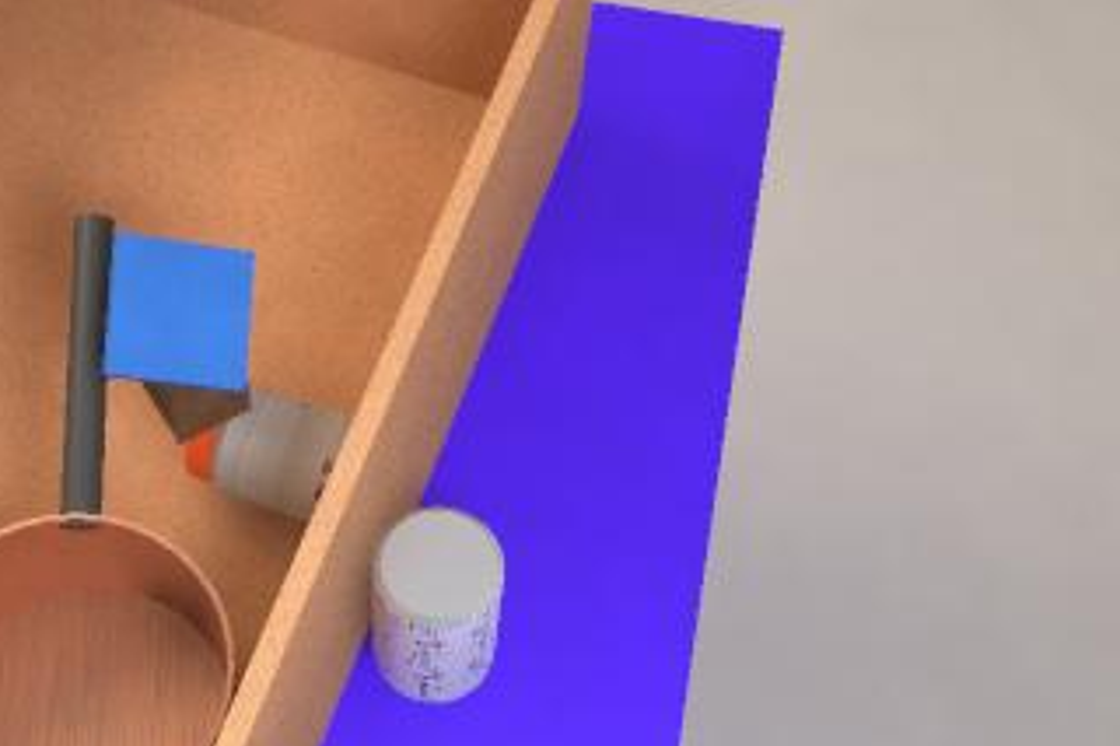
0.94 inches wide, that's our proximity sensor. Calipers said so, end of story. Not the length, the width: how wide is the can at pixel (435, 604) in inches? 2.4 inches
